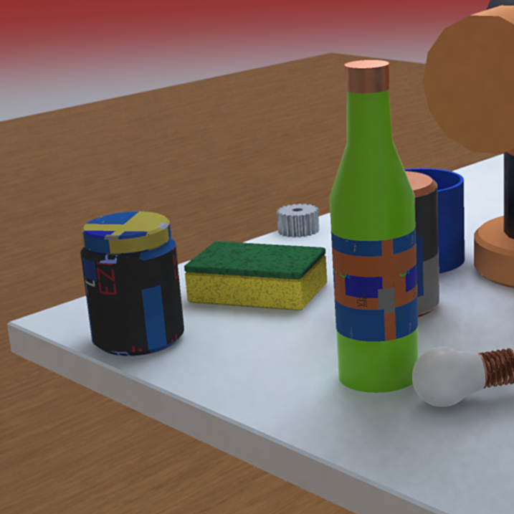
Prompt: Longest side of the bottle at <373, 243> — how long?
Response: 9 in

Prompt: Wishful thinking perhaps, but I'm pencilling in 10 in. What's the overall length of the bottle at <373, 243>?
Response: 9 in

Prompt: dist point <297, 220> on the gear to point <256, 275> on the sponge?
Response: 8 in

